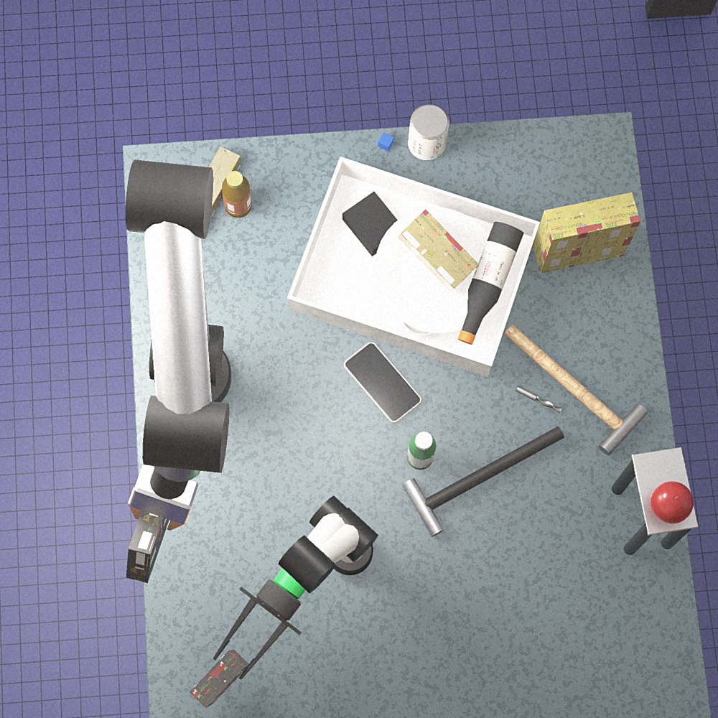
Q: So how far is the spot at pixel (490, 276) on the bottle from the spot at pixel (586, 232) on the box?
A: About 0.6 feet
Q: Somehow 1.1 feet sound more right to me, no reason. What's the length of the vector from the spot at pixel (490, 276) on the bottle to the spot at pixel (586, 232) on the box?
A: About 0.6 feet
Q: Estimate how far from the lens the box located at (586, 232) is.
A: About 10.6 feet
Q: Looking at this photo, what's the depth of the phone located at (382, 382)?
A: About 11 feet
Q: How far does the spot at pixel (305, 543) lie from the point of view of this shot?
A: About 9.5 feet
